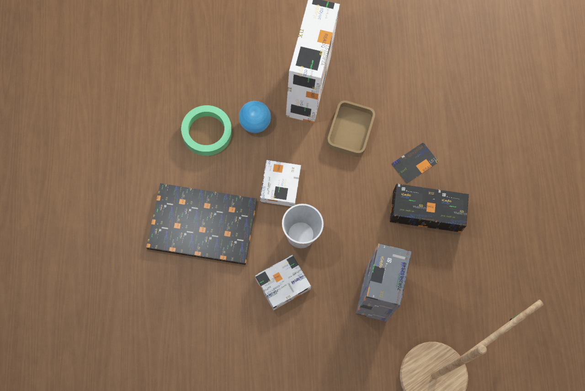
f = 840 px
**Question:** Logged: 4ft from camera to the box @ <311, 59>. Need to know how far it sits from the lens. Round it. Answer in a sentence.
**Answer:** The distance between the lens and the box @ <311, 59> is 4ft.

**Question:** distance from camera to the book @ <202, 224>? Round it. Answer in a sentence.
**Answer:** The depth at the book @ <202, 224> is 4ft.

